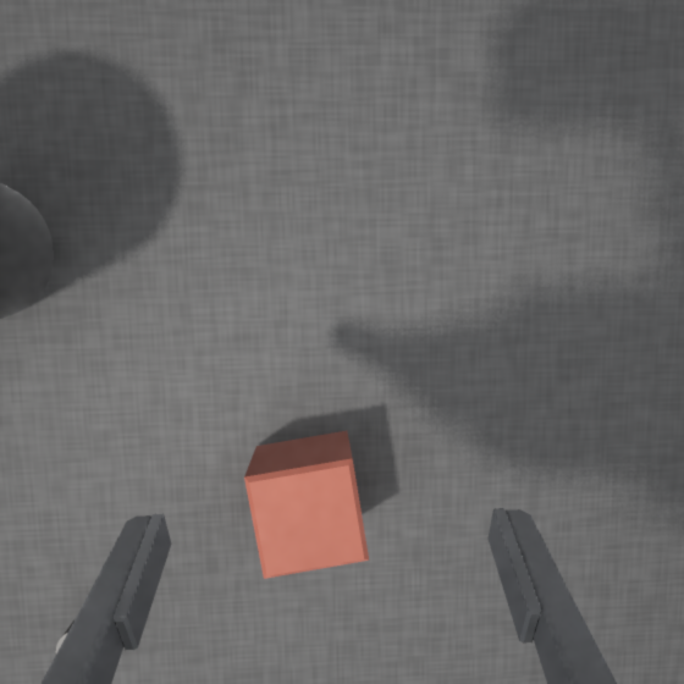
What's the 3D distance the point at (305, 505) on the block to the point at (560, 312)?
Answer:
11.3 centimetres
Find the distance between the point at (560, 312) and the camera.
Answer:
19.1 centimetres
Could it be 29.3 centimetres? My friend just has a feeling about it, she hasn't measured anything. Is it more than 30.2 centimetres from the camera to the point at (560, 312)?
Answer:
no
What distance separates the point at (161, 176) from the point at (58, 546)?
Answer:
14 centimetres
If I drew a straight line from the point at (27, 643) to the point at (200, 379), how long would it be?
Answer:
12.1 centimetres
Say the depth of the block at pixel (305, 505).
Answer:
16.1 centimetres
